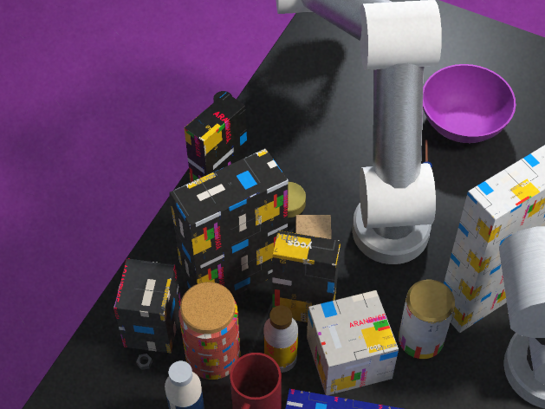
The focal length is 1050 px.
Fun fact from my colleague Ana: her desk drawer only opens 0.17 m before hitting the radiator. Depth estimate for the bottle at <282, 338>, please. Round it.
1.4 m
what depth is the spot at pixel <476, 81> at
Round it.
1.8 m
